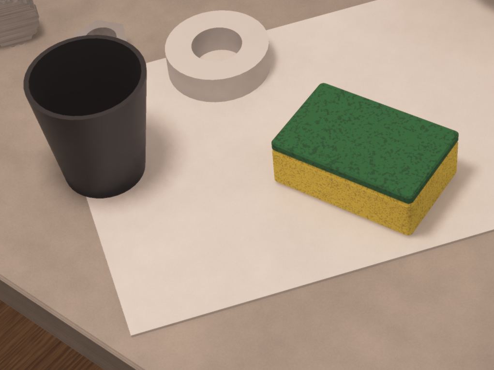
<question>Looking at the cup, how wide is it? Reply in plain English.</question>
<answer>Probably around 6.3 centimetres.</answer>
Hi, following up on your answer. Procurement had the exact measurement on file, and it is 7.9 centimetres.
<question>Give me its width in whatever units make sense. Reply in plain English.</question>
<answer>7.9 centimetres</answer>
